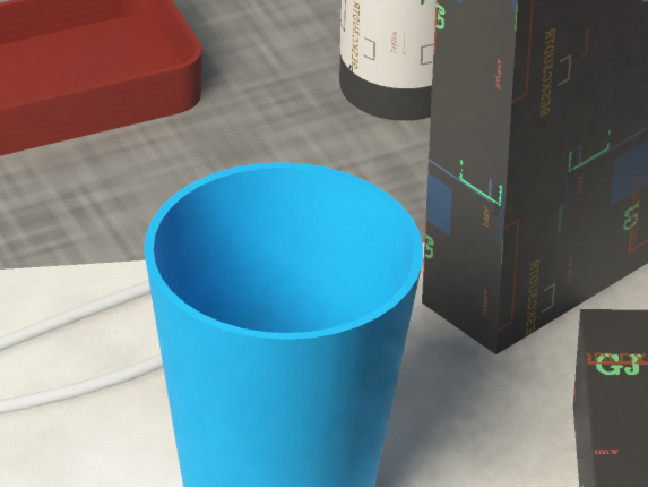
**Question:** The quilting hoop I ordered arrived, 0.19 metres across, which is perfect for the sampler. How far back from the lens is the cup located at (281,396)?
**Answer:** 1.46 metres

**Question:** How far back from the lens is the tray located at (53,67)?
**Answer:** 1.71 metres

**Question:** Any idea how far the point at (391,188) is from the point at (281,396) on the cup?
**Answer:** 0.22 metres

